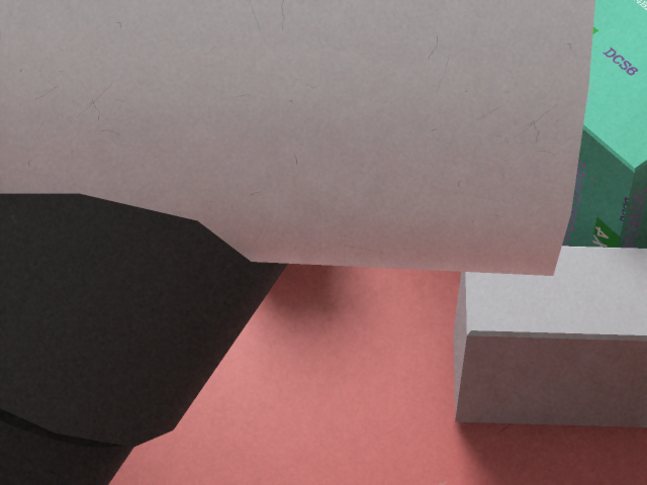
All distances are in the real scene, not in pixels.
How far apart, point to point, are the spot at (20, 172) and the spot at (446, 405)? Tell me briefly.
Roughly 0.38 m in a straight line.
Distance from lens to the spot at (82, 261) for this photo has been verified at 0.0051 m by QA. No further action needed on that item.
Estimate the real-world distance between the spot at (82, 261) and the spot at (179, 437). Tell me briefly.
Somewhere around 0.35 m.
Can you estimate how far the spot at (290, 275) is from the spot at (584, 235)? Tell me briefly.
Looks like 0.1 m.
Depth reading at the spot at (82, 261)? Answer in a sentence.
That 0.0051 m doesn't fit this picture. I'd estimate 0.31 m.
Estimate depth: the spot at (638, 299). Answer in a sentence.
I'd say 0.62 m.
